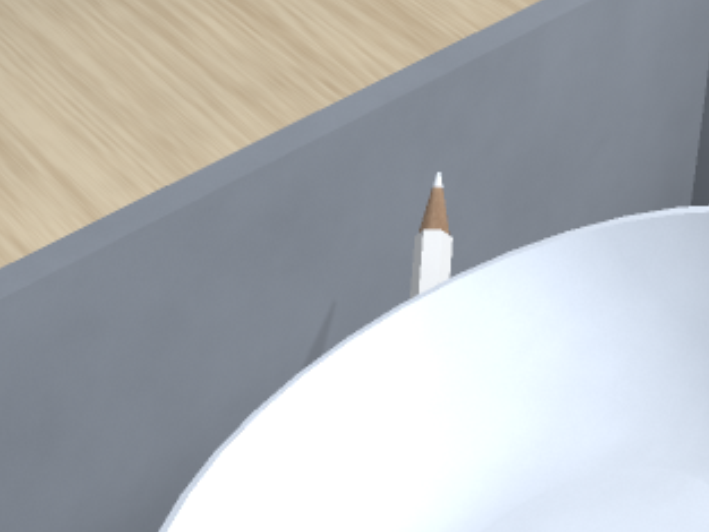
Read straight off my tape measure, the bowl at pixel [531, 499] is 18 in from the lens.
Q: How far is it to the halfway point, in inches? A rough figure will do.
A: 9 in
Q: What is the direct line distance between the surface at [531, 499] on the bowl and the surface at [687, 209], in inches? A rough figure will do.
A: 3 in
